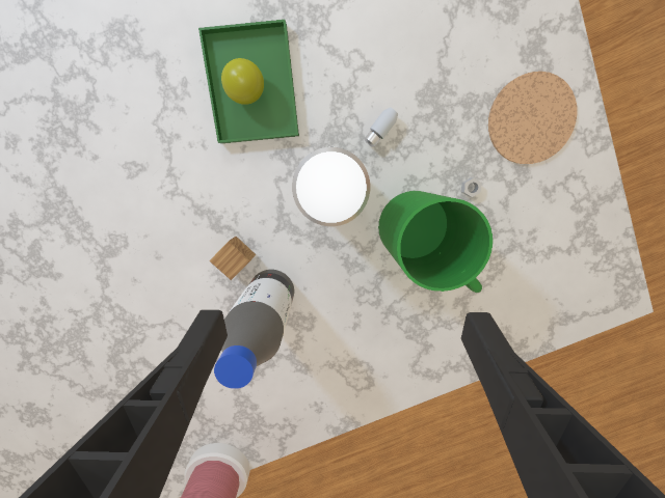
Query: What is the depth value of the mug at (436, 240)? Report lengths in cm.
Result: 40
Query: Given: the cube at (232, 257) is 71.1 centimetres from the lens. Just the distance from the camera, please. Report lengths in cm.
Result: 71.1
